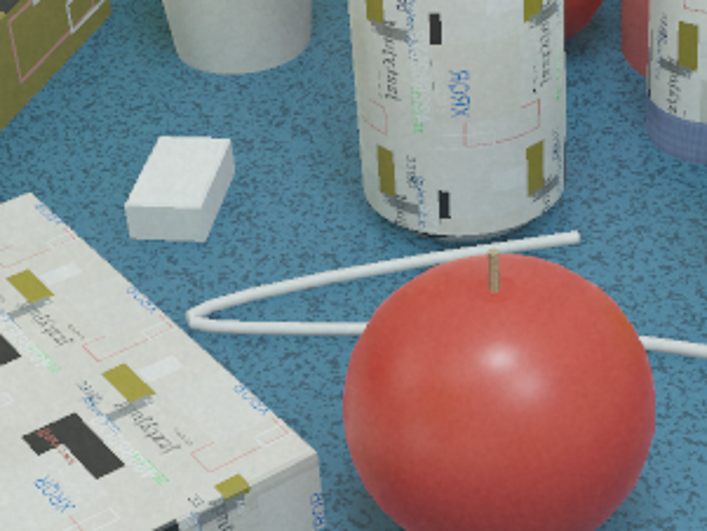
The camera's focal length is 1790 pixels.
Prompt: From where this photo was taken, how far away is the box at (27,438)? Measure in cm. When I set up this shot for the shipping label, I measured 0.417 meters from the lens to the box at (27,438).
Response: 41.7 cm.

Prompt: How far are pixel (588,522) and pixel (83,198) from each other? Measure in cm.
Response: ~22.5 cm.

